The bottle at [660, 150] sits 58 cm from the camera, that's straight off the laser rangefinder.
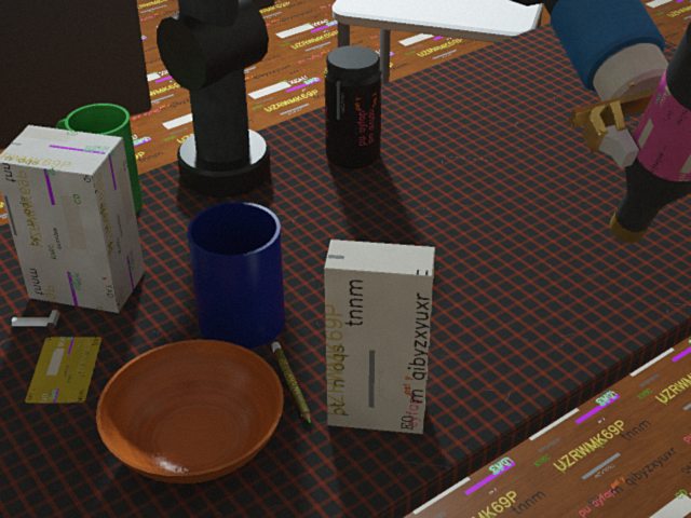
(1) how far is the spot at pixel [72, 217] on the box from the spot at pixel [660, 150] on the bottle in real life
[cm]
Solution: 43.2
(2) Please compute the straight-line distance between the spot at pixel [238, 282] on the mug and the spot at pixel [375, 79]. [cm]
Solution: 28.6
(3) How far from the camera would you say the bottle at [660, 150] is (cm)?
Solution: 58
